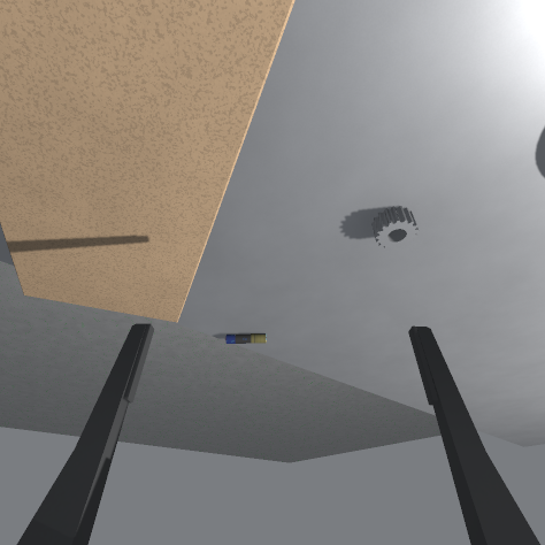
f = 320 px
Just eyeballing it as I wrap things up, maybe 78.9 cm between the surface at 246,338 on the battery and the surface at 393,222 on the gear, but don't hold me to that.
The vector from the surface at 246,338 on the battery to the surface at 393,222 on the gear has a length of 20.8 cm.
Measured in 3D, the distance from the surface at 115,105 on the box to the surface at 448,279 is 27.8 cm.
